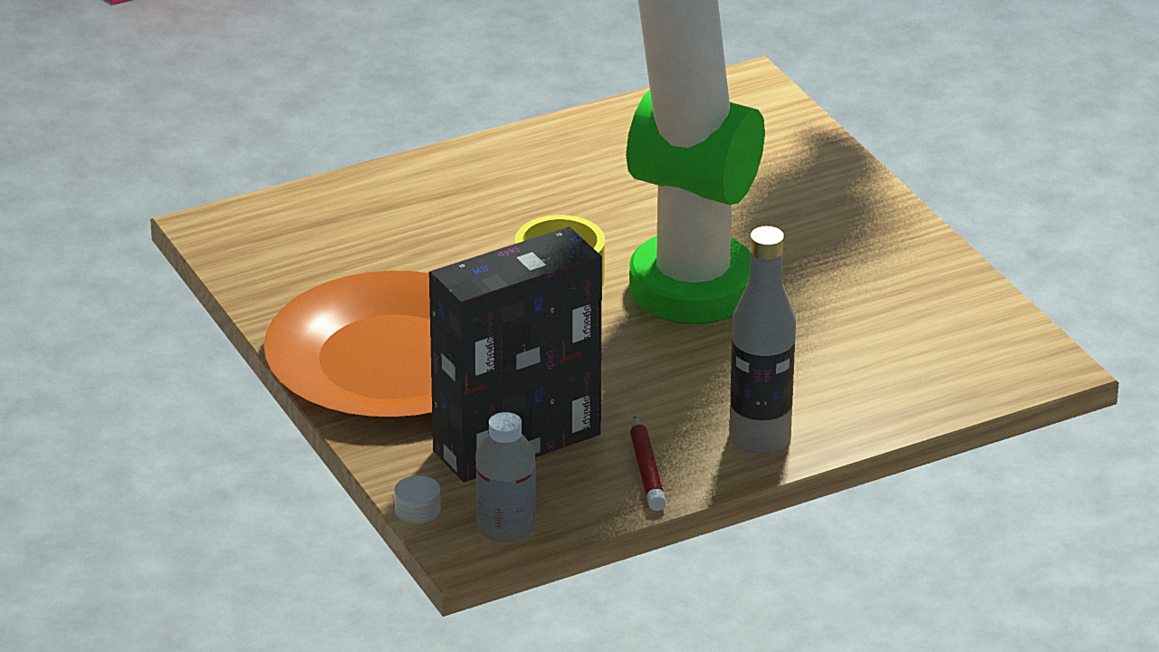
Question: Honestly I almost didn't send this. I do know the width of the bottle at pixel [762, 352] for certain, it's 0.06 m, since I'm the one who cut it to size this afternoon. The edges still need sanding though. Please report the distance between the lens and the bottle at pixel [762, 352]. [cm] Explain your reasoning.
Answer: Real size = 6.0 cm (given)
Edge pixels: (731, 339), (794, 341)
Size in the image = √((794 − 731)² + (341 − 339)²) = 63 px
Focal length ≈ 3910 px
Depth = focal length × real size ÷ size in the image = 3910 × 6.0 ÷ 63 = 372.4 cm
